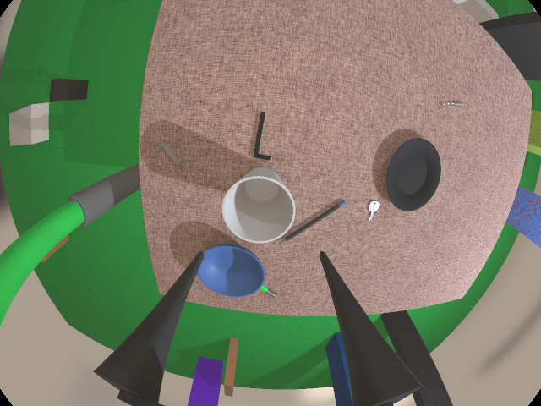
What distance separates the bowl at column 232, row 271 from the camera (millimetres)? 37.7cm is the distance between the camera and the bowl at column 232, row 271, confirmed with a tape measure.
377 millimeters
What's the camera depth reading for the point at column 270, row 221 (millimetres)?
around 272 millimeters
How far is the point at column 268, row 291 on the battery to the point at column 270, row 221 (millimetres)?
around 194 millimeters
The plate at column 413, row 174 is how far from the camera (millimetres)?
around 301 millimeters
